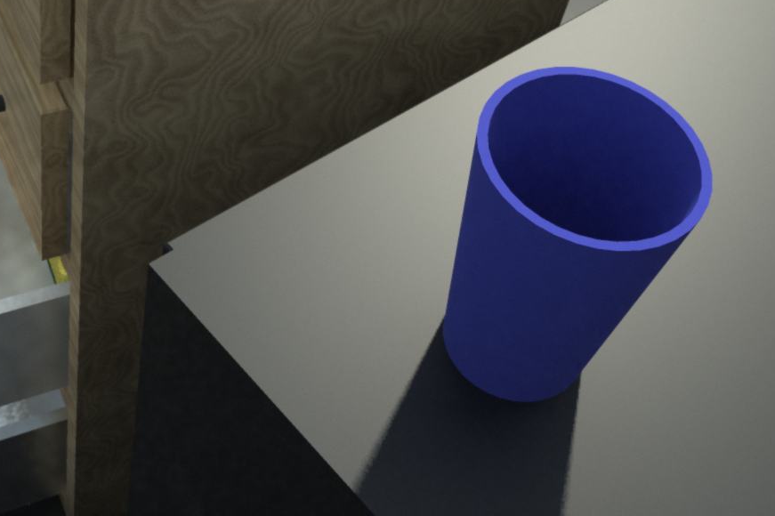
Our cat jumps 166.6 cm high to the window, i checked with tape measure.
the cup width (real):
6.1 cm
